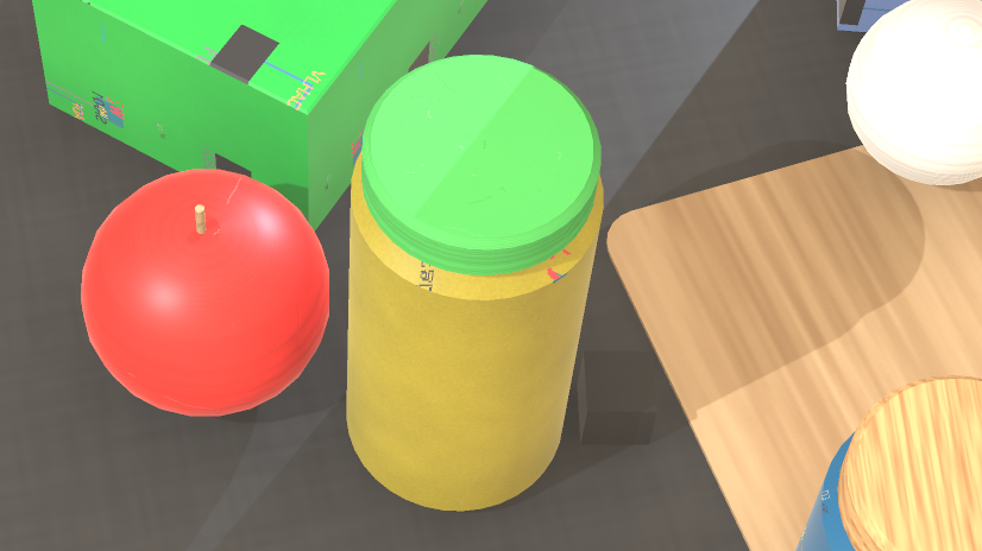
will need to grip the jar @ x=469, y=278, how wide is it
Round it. 6 cm.
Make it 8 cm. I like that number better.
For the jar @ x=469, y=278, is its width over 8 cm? Nope.
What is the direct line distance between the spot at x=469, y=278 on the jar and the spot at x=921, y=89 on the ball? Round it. 19 cm.
